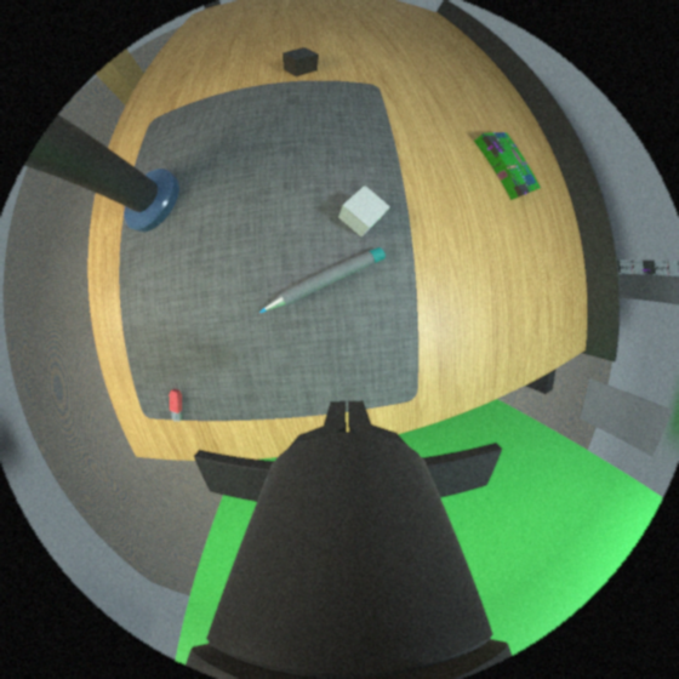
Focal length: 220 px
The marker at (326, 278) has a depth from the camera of 22.2 cm.
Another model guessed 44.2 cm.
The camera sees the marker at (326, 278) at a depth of 22.2 cm.
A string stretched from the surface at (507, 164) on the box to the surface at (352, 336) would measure 38.2 cm.
